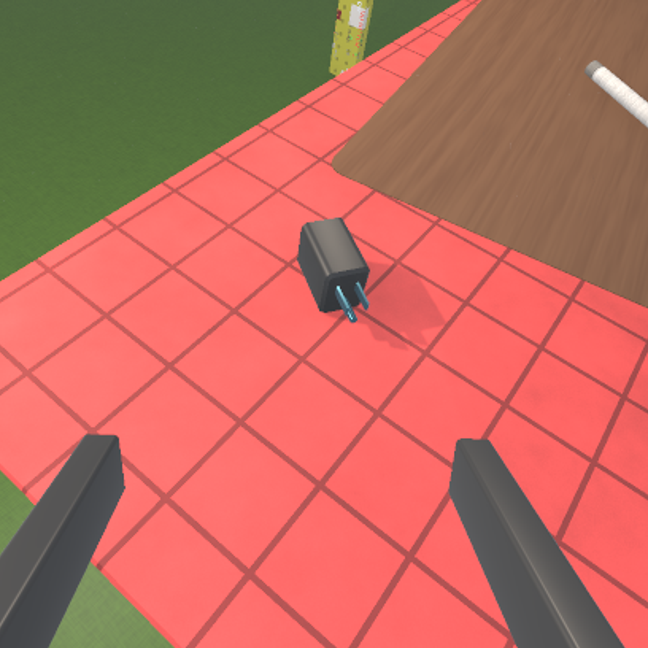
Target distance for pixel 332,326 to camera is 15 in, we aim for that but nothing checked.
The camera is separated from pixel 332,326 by 12.5 in.
